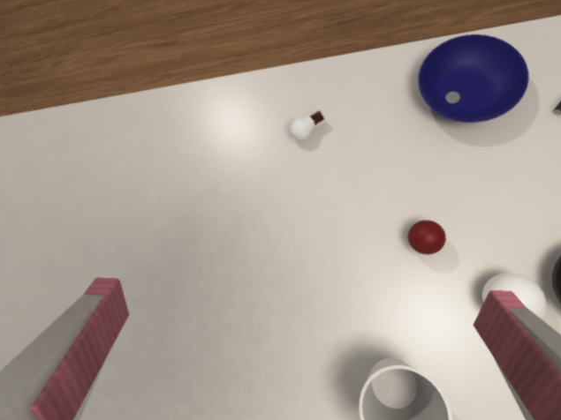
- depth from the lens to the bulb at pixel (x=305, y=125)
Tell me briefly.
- I'd say 45 cm.
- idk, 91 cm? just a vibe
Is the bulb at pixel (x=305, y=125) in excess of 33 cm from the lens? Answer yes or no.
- Yes
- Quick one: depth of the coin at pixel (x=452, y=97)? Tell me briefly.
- Roughly 44 cm from the viewpoint.
